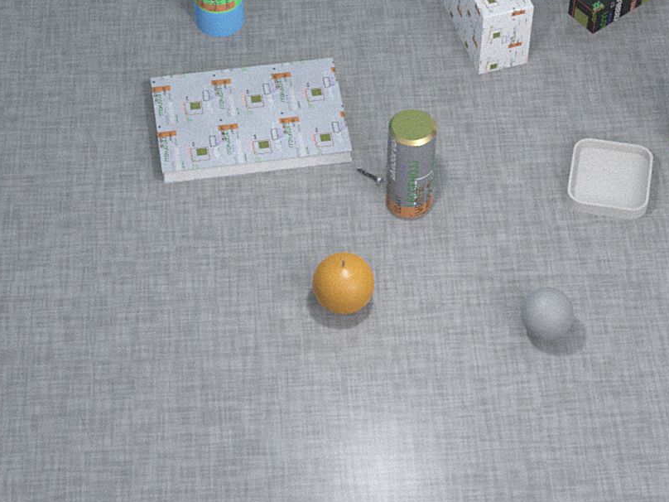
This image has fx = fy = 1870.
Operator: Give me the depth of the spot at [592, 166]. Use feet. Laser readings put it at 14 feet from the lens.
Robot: 14
